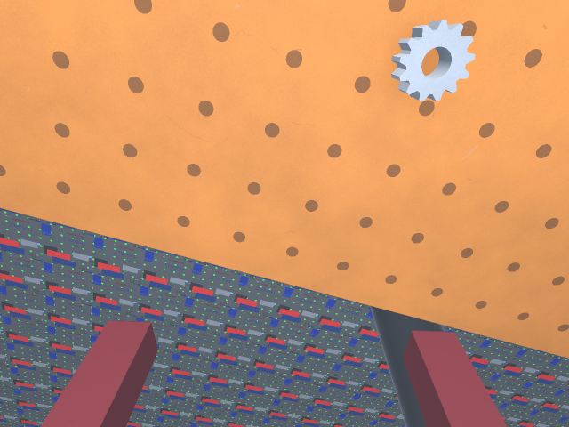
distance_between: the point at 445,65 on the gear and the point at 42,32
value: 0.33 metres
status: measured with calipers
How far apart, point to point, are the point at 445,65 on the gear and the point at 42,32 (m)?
It's 0.33 metres.
